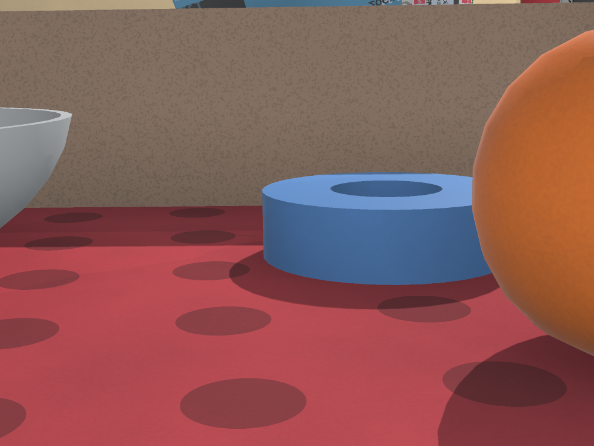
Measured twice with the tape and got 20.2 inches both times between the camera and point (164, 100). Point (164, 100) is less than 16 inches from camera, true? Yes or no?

No.

